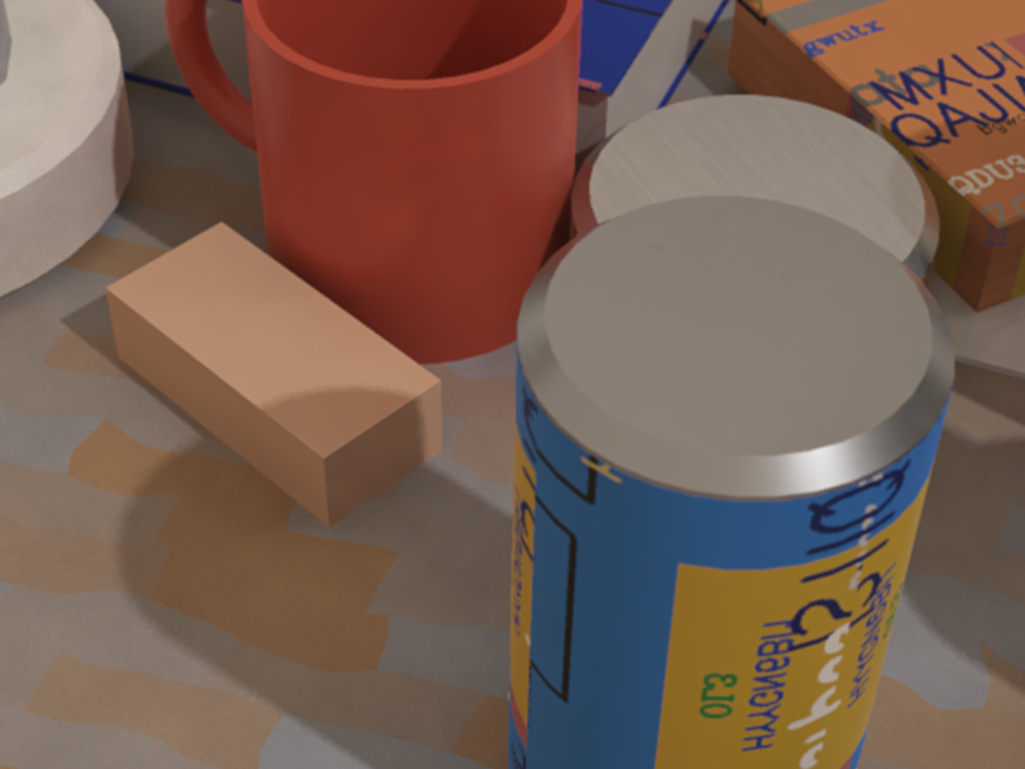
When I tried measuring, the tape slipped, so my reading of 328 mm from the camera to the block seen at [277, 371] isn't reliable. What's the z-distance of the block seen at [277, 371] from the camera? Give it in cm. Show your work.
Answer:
Actual span ≈ 4.0 cm
Opposite edges: (218, 437), (329, 300)
Apparent span = √((329 − 218)² + (437 − 300)²) = 176 px
Focal length ≈ 1940 px
Distance from the camera = focal length × actual span ÷ apparent span = 1940 × 4.0 ÷ 176 = 44.1 cm
